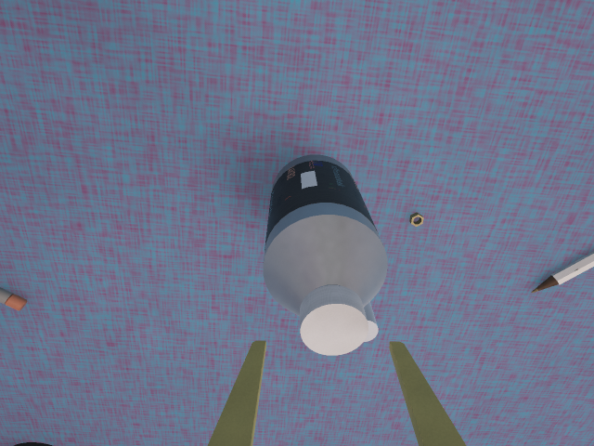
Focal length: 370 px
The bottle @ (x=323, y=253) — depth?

Depth: 178 millimetres.

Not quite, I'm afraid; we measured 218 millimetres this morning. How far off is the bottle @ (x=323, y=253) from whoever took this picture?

From what you told me, 218 millimetres.

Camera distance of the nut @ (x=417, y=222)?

377 millimetres from the camera.

